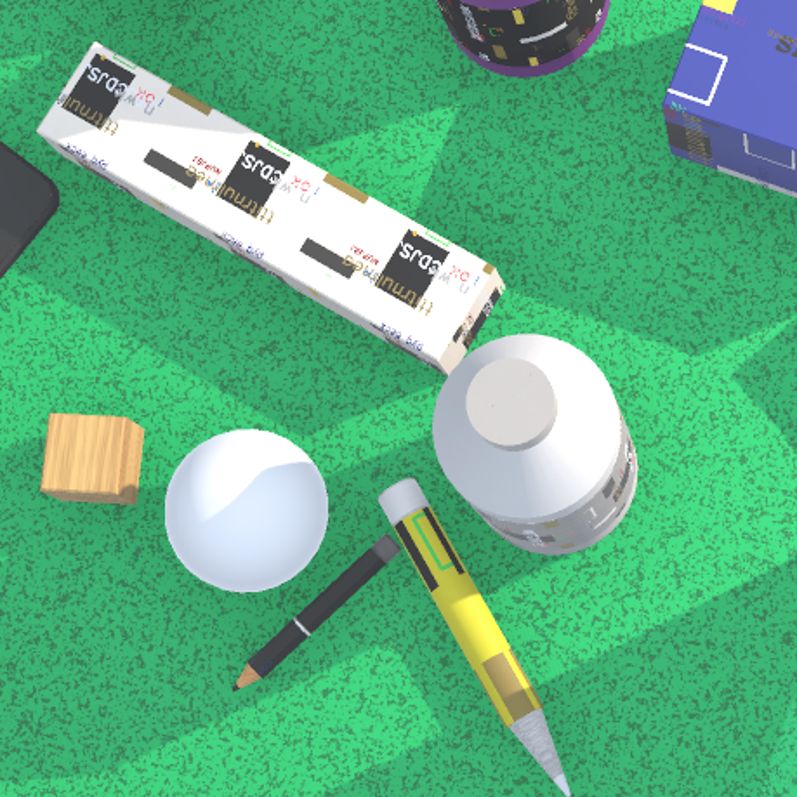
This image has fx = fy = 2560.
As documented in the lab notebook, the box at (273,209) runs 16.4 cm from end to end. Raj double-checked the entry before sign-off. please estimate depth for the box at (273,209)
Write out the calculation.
Physical size ≈ 16.4 cm (given)
Edges: (64, 89), (480, 327)
Apparent size = √((480 − 64)² + (327 − 89)²) = 479 px
Distance = focal length × physical size / apparent size = 2560 × 16.4 / 479 = 87.6 cm
